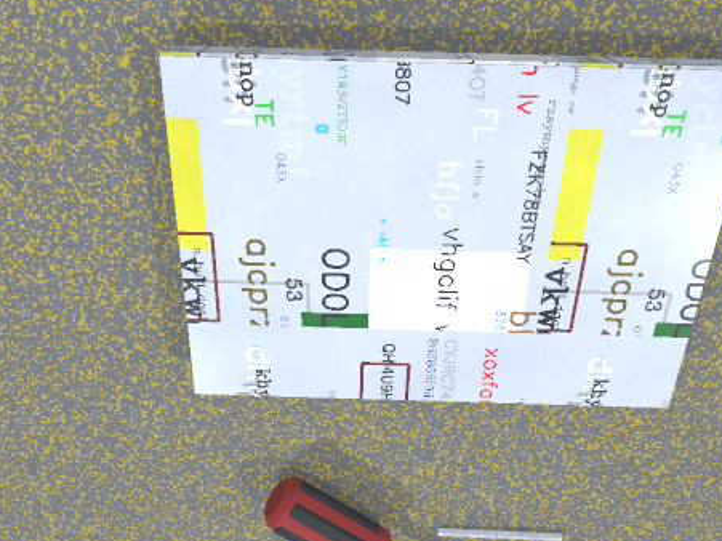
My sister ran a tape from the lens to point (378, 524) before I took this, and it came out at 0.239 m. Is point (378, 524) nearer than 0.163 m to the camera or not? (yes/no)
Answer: No.
